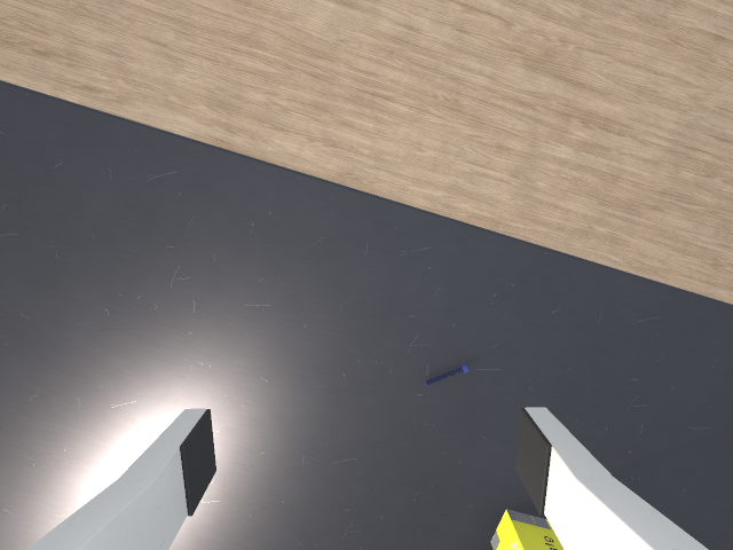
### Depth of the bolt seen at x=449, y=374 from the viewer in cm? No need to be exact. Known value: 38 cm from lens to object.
38 cm

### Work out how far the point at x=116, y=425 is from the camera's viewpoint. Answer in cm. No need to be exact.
around 40 cm

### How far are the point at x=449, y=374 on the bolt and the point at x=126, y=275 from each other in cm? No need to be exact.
around 33 cm

